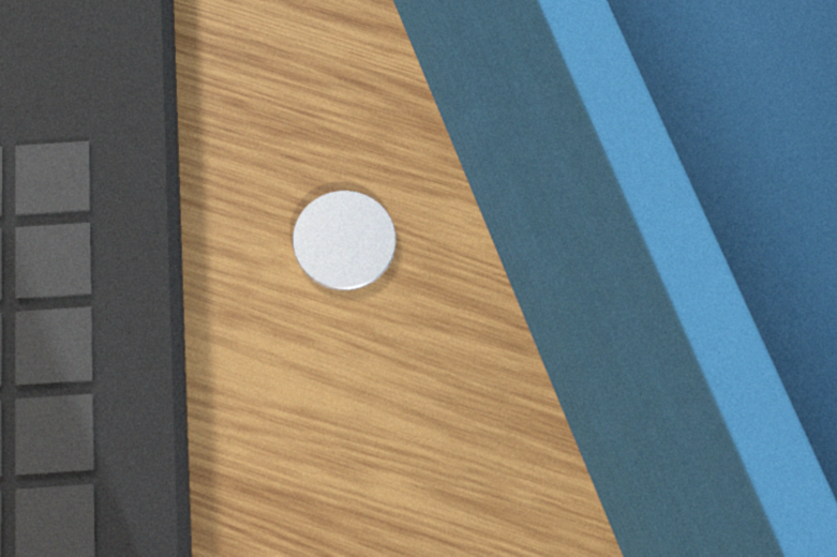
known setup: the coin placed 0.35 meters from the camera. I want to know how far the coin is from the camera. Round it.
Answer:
0.35 meters
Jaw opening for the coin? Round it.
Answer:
approximately 0.02 meters
